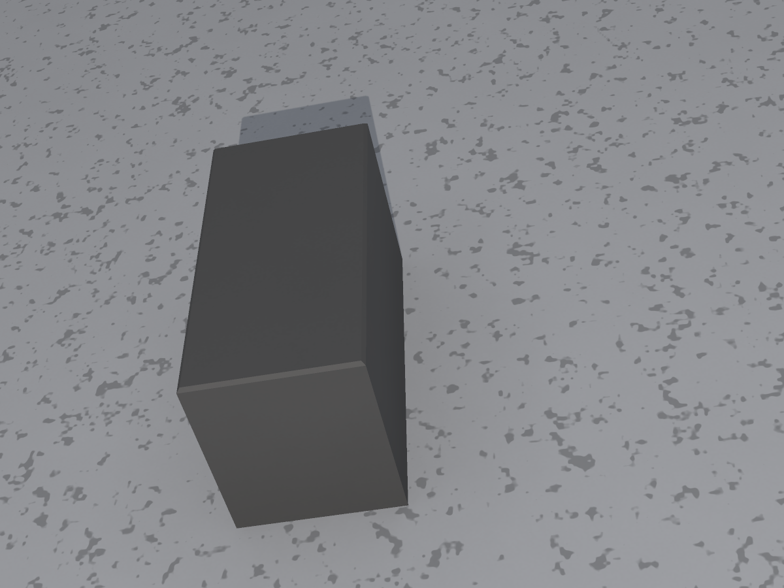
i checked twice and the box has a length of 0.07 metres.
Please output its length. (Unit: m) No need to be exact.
Along its longest axis, the box measures 0.07 metres.

